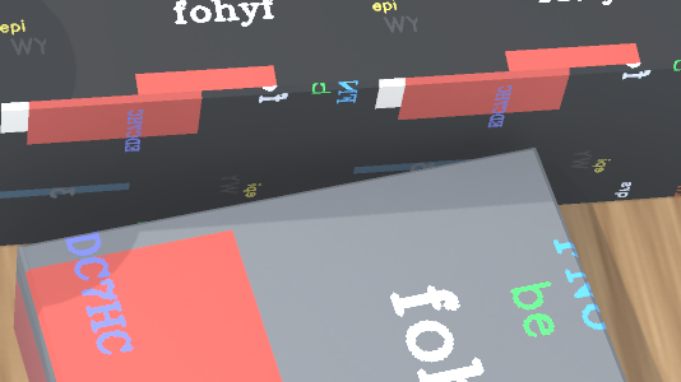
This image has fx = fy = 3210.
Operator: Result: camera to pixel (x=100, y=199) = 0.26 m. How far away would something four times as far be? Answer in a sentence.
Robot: It works out to 1.04 m.
